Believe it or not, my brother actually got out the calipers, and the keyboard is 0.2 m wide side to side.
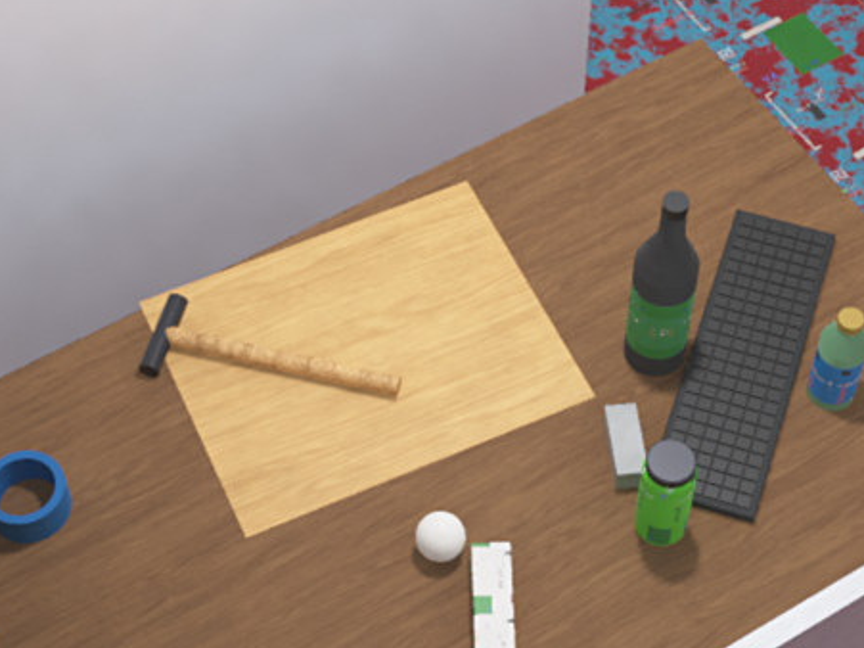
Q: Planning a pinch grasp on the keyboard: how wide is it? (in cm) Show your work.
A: True span = 20.0 cm (as stated)
So the width is 20.0 cm.
